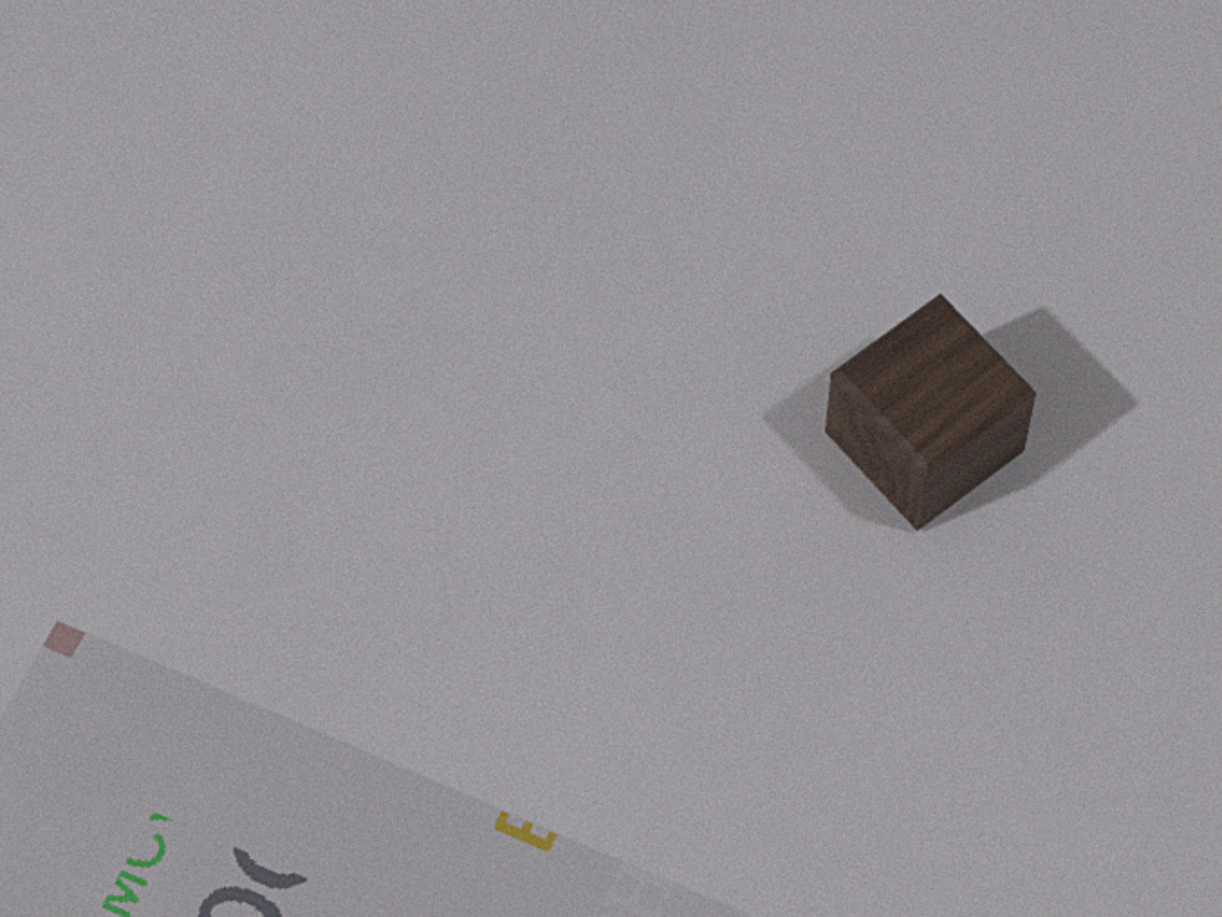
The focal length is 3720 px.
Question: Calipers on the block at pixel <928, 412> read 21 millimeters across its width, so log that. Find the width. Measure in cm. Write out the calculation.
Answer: Physical size = 2.1 cm, as given
So the width is 2.1 cm.
